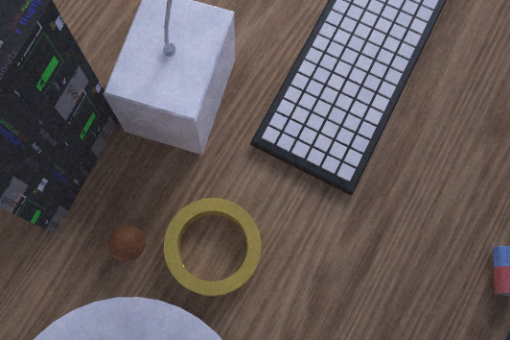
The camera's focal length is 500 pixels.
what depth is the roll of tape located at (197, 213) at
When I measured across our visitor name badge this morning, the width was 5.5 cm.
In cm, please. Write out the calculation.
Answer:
Real size ≈ 10.3 cm
Opposite edges: (164, 246), (260, 246)
Apparent size = 260 - 164 = 96 px
Depth = focal length · real size / apparent size = 500 · 10.3 / 96 = 53.6 cm
